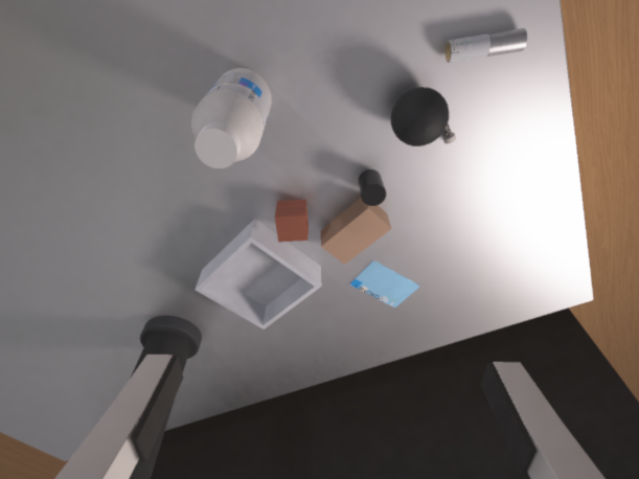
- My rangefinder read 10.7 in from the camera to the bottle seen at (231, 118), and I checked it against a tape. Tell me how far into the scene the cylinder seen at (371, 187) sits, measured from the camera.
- Approx. 15.4 in.
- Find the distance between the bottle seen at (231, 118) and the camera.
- 10.7 in.
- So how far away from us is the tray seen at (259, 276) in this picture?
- Approx. 20 in.
